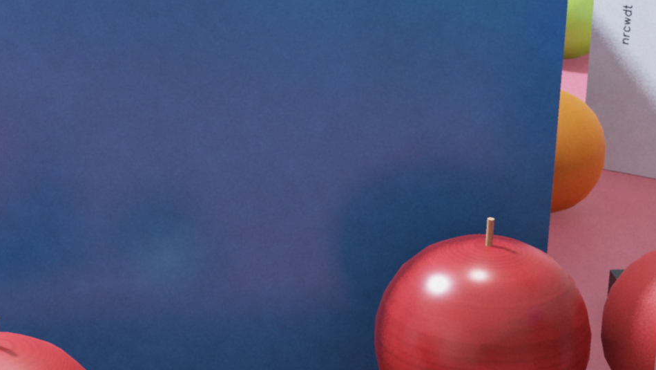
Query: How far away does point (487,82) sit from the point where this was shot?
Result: 34 in
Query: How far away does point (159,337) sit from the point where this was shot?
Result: 35 in
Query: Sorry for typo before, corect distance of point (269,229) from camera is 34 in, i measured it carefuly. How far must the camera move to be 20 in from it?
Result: 14 in
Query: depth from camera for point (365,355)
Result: 35 in
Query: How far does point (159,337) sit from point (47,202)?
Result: 3 in
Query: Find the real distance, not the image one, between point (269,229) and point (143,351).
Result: 3 in
